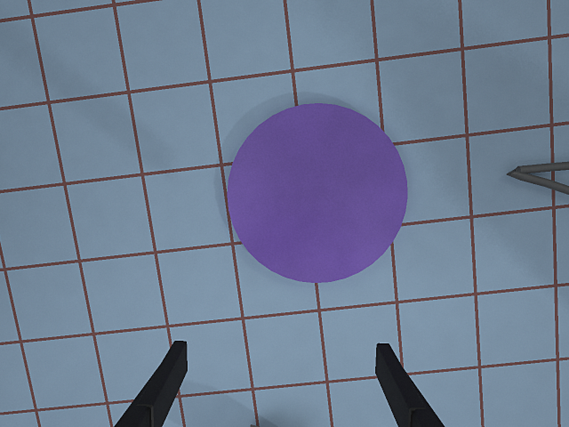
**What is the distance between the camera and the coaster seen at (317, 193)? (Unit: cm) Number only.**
19.5

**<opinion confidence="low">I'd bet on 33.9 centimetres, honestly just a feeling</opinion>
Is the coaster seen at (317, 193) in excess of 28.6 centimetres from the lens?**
nope

